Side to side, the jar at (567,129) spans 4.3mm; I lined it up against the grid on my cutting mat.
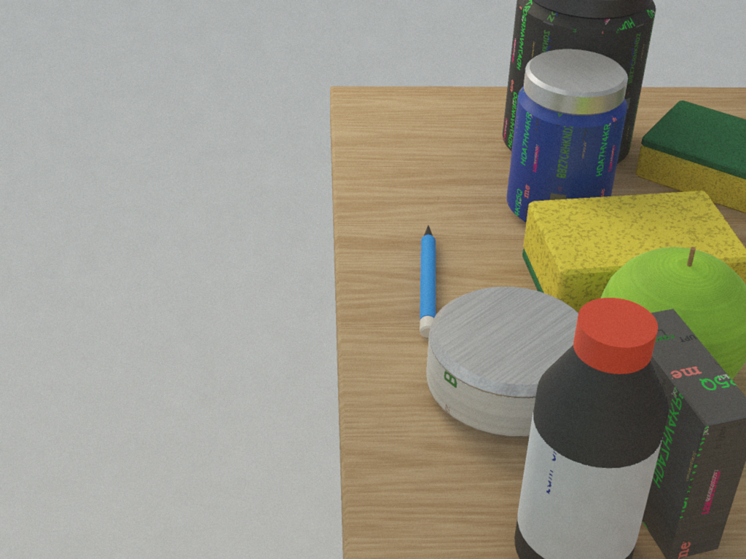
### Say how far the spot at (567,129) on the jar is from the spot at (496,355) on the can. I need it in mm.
166mm

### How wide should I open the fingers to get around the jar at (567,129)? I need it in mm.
About 63mm, going by the photo. Is 4.3mm a typo?

